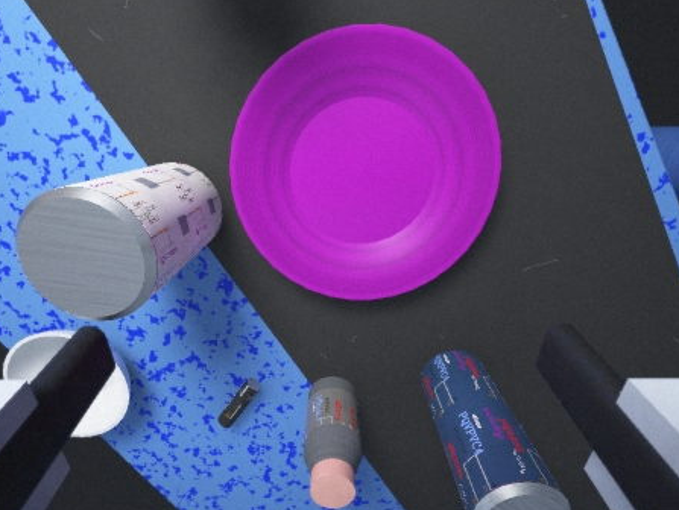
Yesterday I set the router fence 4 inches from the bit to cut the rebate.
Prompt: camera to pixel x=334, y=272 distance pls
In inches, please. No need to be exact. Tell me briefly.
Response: The camera is 11 inches from pixel x=334, y=272.

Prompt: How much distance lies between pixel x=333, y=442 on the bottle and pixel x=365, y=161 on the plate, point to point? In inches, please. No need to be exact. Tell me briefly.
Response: About 8 inches apart.

